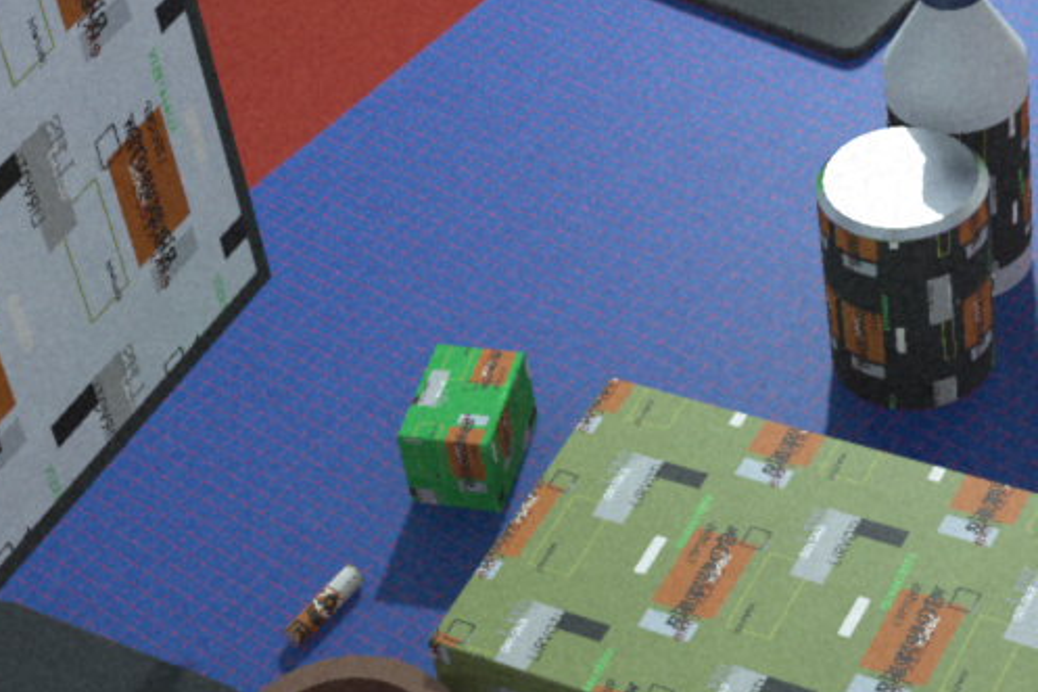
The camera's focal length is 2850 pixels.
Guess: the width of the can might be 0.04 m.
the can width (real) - 0.07 m
